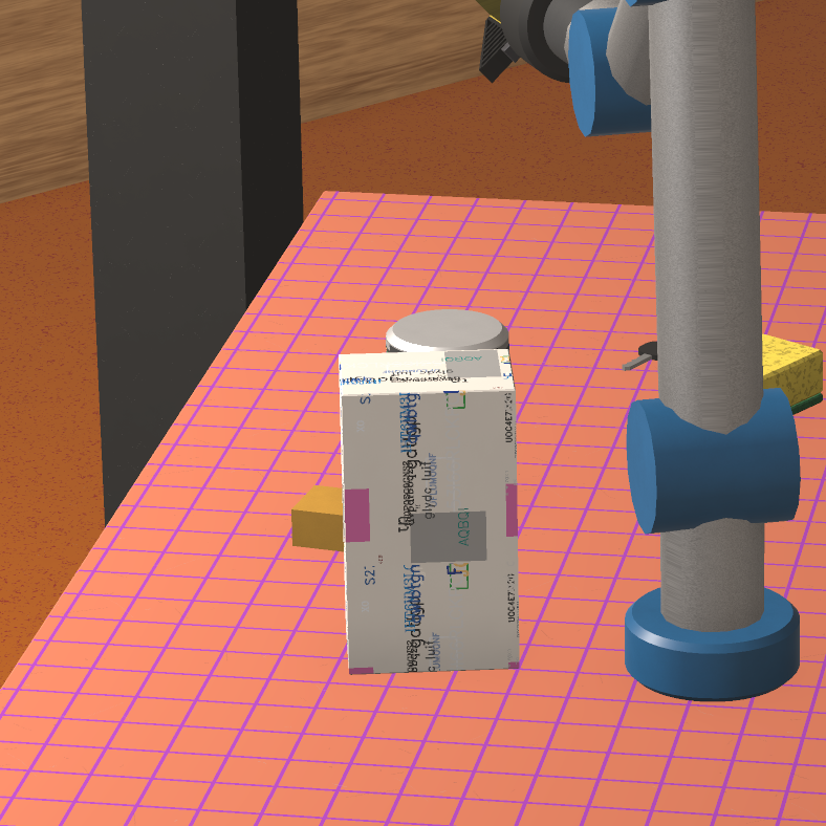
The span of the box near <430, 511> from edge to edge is 0.1 m.
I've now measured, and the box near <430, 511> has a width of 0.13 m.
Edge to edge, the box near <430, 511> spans 0.13 m.
